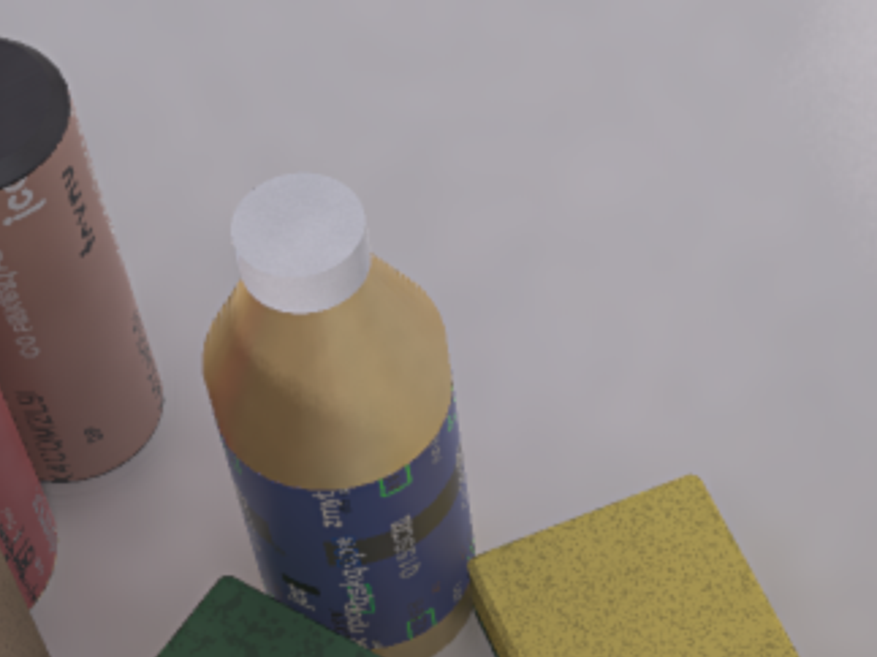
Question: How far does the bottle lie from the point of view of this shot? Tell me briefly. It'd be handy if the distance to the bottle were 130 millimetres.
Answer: About 543 millimetres from the camera.

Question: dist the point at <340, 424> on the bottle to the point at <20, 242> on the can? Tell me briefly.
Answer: Roughly 104 millimetres in a straight line.

